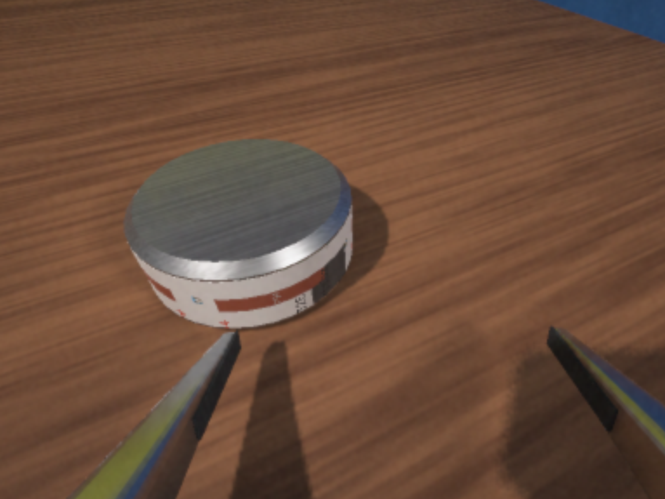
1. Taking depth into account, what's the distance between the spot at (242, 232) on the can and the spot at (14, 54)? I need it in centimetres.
36.3 centimeters
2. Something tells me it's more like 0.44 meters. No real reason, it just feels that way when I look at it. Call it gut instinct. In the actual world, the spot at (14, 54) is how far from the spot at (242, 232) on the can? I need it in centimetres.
36.3 centimeters
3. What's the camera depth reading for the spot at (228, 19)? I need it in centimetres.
43.4 centimeters
